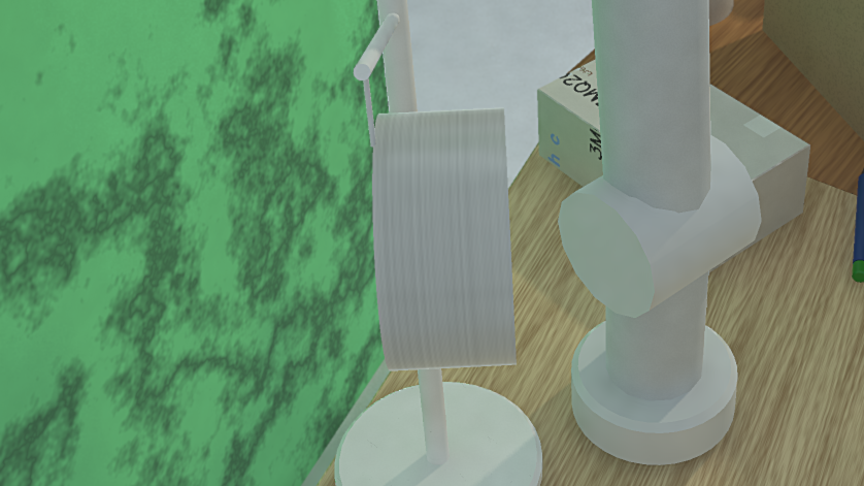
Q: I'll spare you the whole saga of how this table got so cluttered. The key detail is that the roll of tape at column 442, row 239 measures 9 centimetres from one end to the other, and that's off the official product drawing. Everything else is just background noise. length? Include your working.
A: Real size ≈ 9.0 cm (given)
There's nothing to calculate: the length is 9.0 cm.
